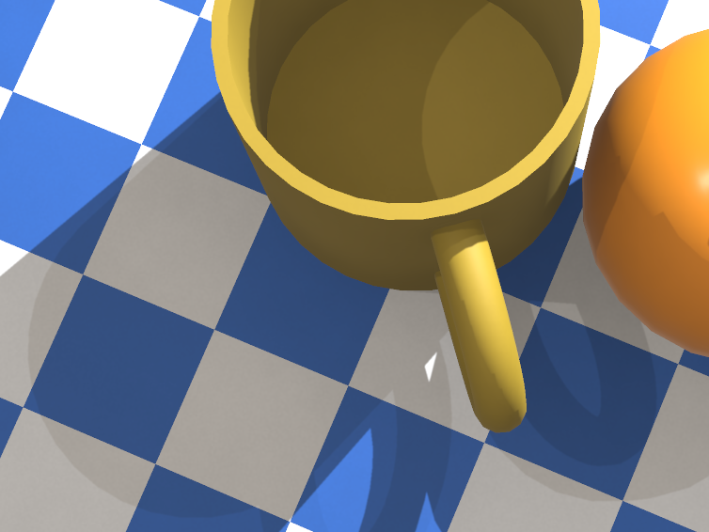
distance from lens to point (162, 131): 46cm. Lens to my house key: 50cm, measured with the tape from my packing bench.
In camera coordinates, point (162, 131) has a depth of 46cm.
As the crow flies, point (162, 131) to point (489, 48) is 7cm.
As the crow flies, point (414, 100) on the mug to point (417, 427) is 7cm.
